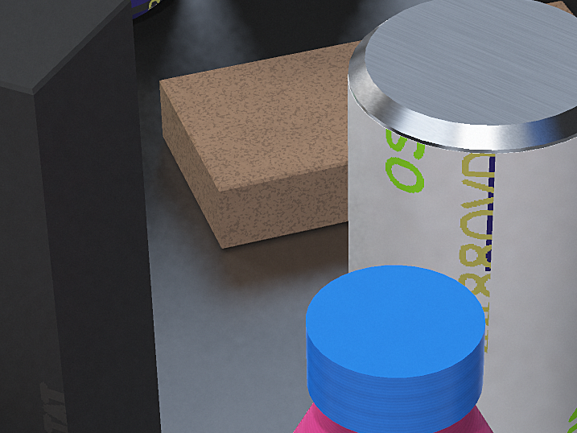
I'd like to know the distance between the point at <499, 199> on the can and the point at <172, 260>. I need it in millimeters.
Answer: 177 mm
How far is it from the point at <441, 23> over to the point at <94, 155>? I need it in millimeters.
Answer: 122 mm
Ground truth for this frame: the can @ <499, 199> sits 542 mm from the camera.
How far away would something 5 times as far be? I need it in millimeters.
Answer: 2710 mm
